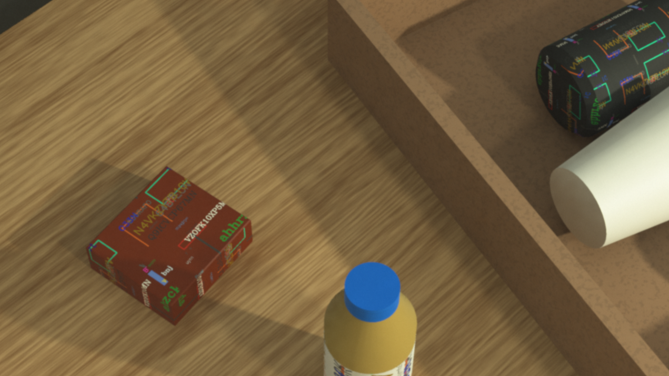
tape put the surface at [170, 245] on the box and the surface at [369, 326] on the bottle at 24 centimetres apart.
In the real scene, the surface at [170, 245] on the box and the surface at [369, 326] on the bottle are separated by 24 centimetres, point to point.
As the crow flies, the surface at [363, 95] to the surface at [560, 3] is 22.6 centimetres.
